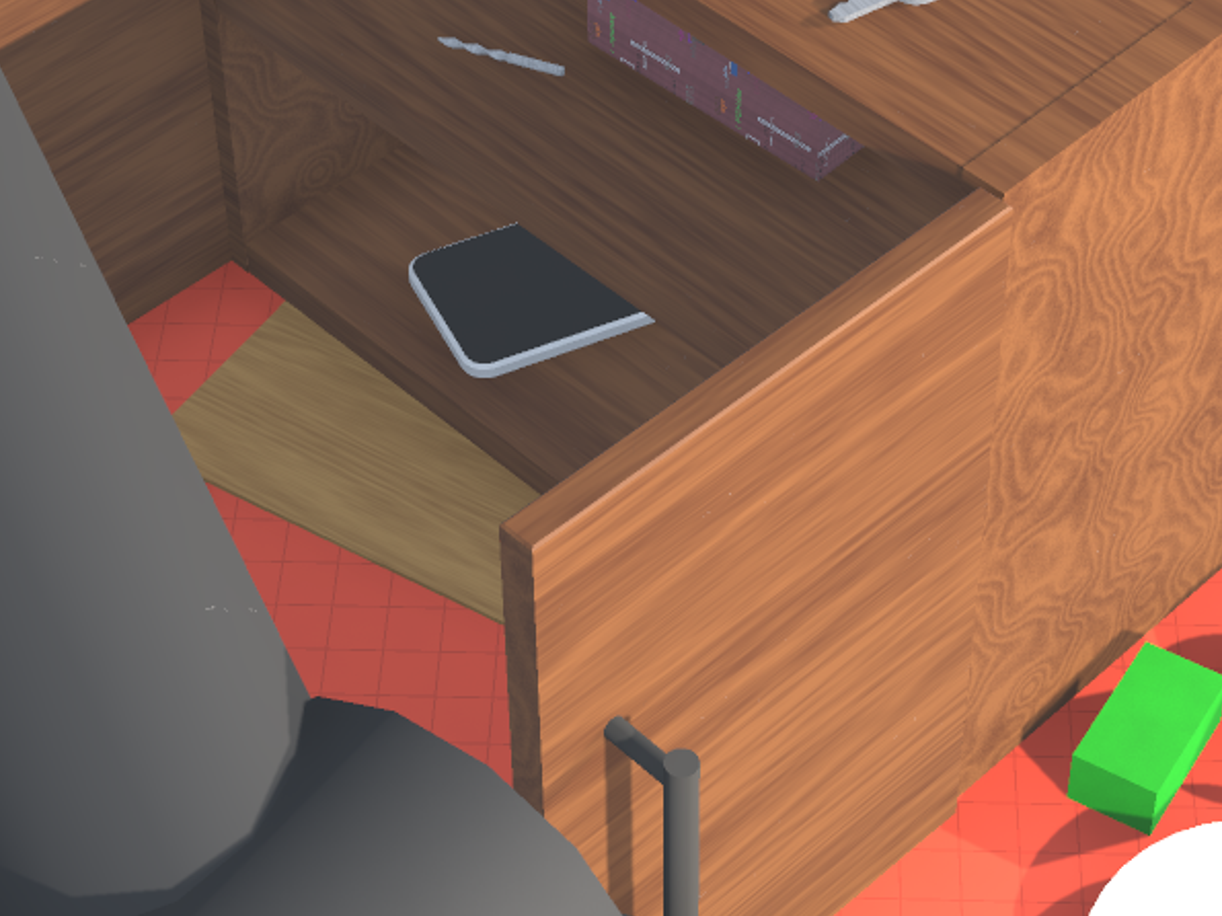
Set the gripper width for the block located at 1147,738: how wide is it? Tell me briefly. About 0.04 meters across.
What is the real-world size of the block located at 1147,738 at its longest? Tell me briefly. 0.07 meters end to end.
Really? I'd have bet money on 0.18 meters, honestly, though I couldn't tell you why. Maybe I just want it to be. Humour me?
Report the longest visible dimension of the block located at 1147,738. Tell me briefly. Around 0.07 meters long.
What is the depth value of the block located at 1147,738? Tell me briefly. Roughly 1.24 meters.
